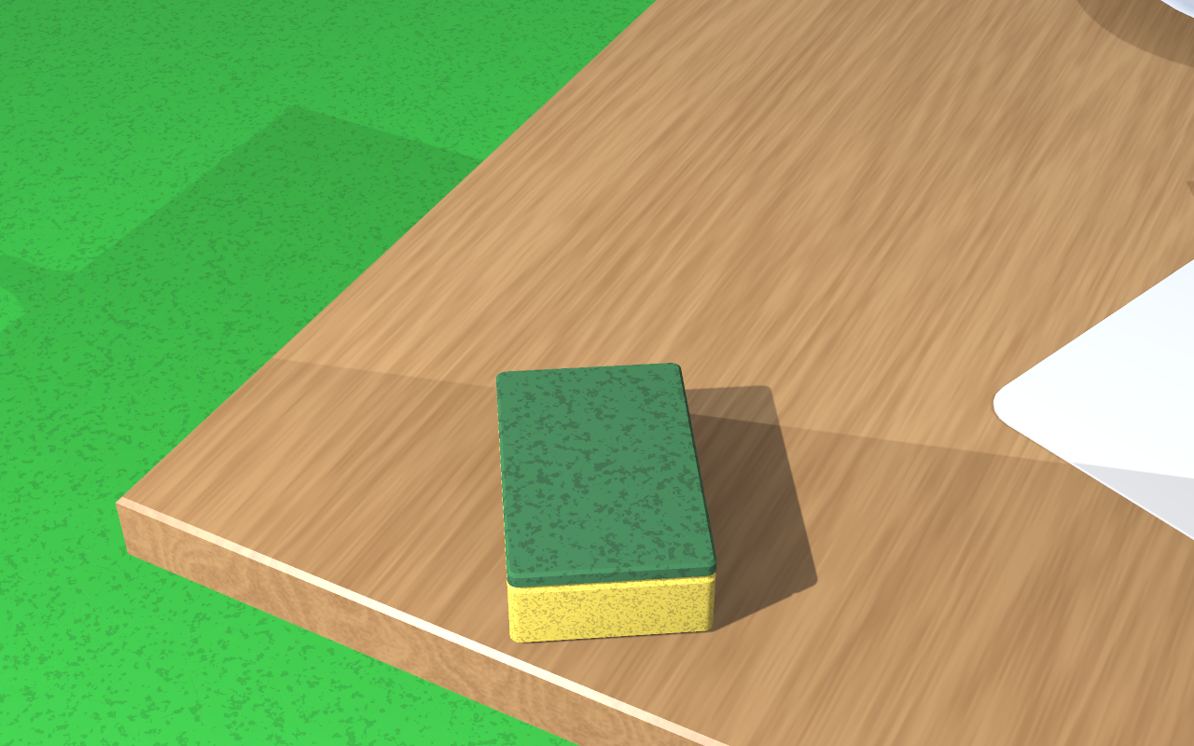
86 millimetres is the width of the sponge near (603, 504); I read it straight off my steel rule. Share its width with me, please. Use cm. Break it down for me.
Physical size = 8.6 cm, as given
There's nothing to calculate: the width is 8.6 cm.
